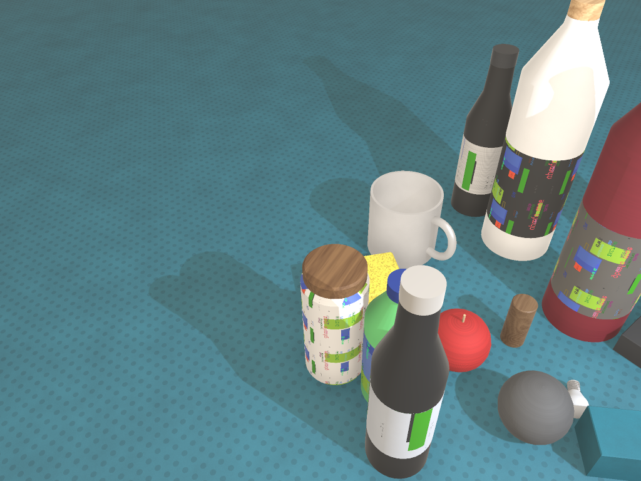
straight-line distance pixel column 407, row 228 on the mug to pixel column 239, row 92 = 56.7 centimeters
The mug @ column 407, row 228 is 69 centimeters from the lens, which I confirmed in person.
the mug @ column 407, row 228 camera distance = 69 centimeters
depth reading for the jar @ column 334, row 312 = 51.1 centimeters
